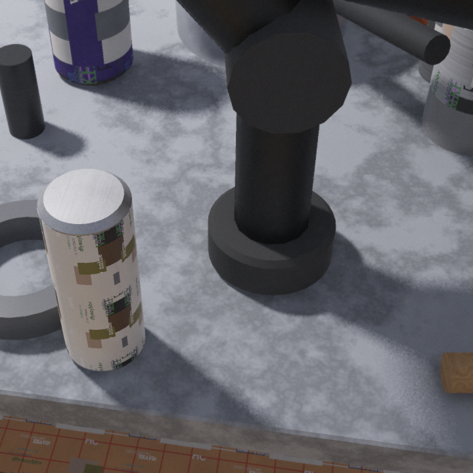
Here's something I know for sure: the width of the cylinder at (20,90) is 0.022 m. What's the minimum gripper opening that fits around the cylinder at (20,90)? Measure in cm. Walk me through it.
Actual span ≈ 2.2 cm, as given
Answer: 2.2 cm
